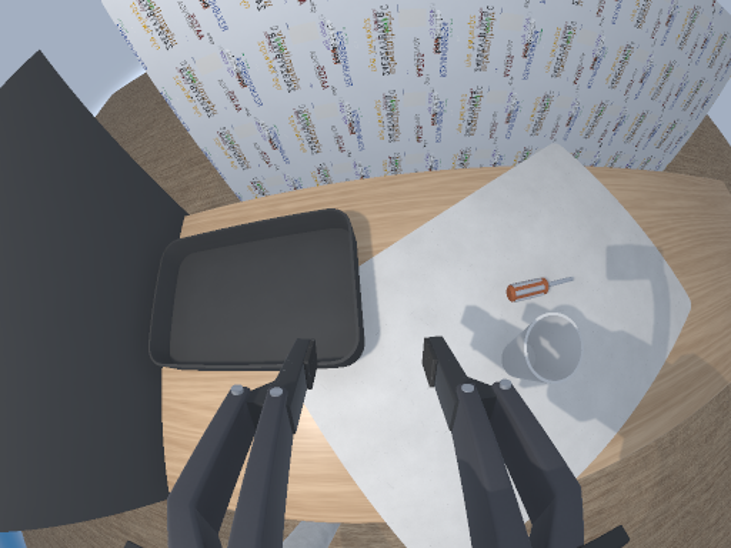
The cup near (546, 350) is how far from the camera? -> ~29.4 centimetres
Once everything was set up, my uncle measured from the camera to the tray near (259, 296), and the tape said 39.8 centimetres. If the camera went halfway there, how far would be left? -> 19.9 centimetres
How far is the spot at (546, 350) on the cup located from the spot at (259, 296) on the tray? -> ~38.7 centimetres
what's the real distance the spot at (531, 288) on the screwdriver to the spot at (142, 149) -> ~292.4 centimetres
